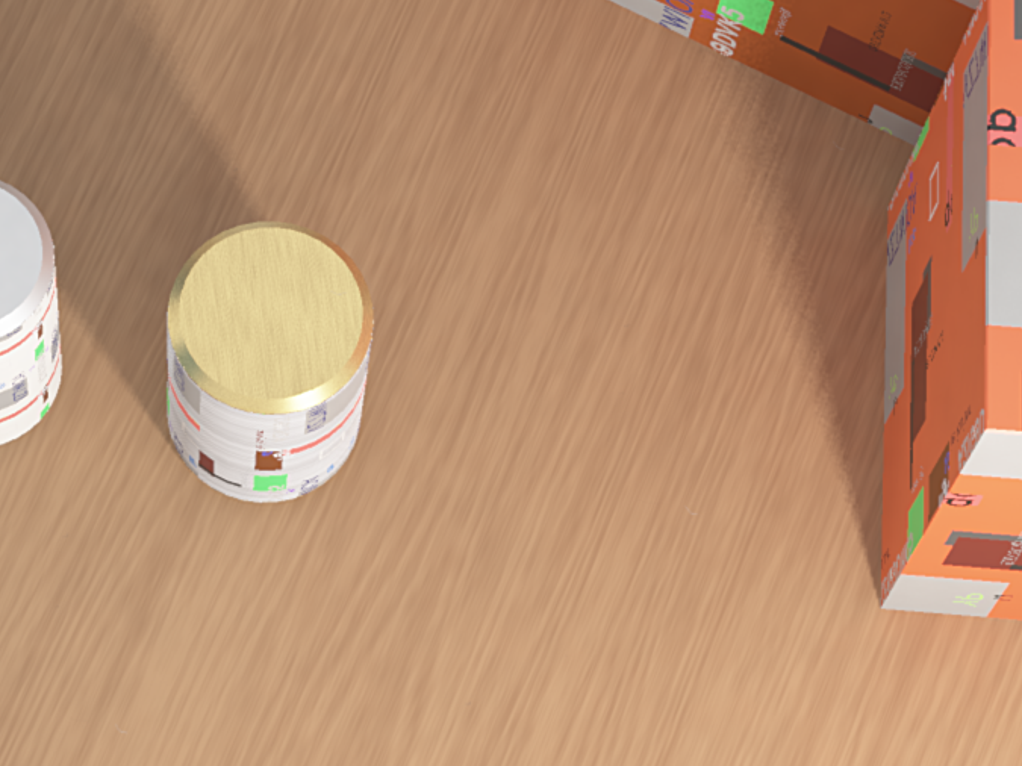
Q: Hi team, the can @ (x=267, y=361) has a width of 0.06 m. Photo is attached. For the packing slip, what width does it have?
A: 0.06 m.
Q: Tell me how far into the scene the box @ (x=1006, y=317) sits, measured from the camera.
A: 1.12 m.
